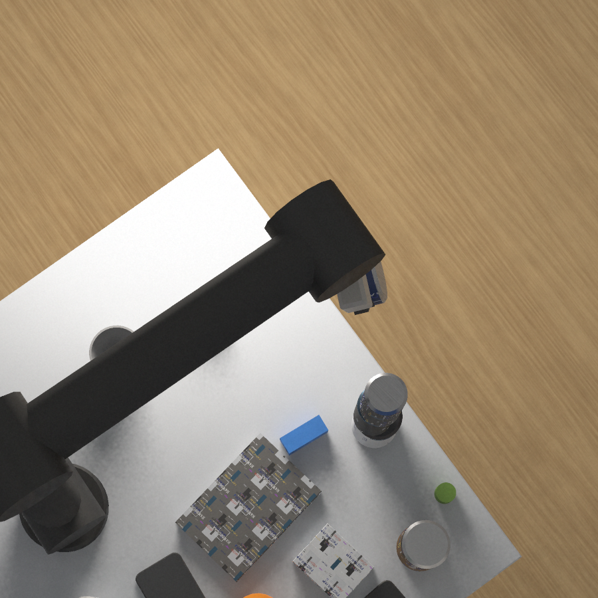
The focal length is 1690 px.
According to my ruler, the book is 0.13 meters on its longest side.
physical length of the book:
0.13 meters
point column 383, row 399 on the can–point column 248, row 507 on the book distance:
0.31 meters
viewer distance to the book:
1.79 meters
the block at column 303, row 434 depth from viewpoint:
1.79 meters
